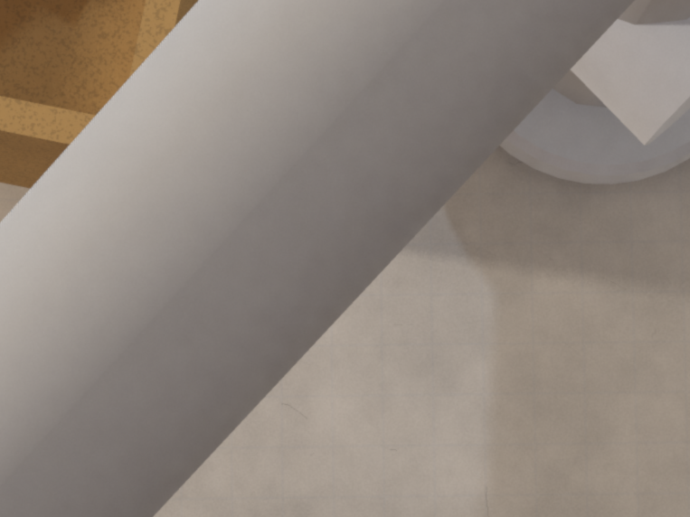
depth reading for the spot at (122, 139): 0.758 m.
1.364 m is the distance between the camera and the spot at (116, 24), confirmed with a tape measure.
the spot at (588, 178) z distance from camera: 1.341 m.
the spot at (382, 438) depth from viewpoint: 1.348 m.
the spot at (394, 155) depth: 0.743 m.
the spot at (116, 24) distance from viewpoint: 1.364 m.
